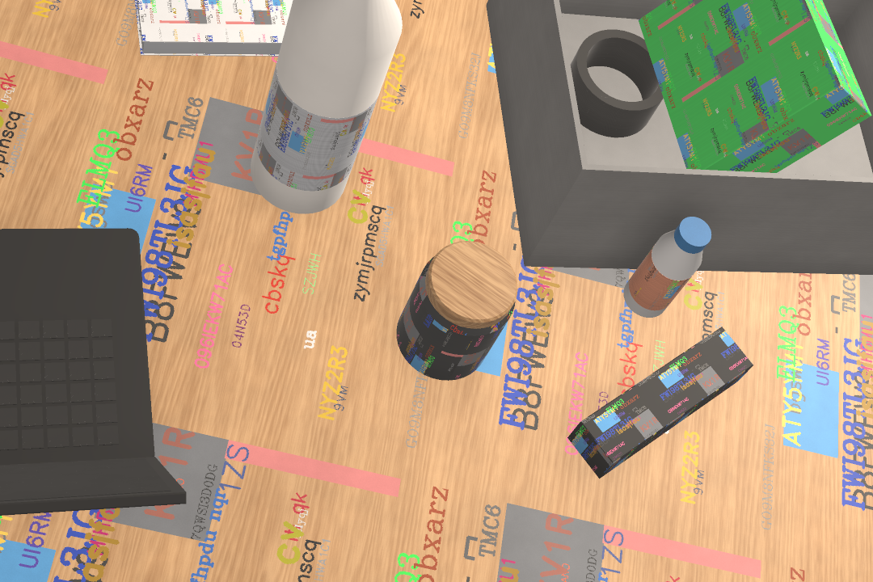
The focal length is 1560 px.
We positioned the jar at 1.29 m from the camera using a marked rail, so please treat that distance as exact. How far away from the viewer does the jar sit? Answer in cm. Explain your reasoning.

Depth = 129.0 cm (as stated)
Answer: 129.0 cm
